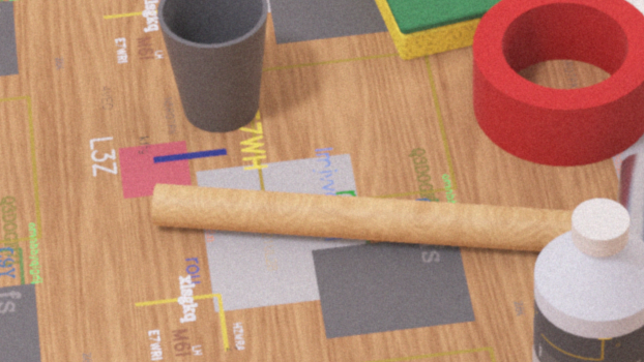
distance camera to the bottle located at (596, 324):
155 cm
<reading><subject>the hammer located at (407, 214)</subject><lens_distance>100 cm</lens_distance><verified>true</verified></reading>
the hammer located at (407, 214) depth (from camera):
100 cm
